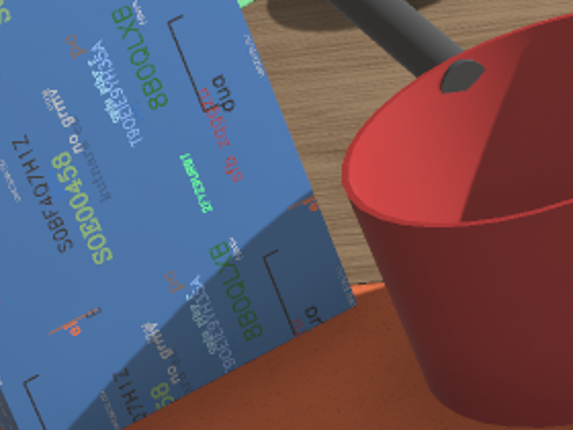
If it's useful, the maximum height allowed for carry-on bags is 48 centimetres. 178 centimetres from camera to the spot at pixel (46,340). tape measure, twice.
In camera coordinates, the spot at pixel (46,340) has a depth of 178 centimetres.
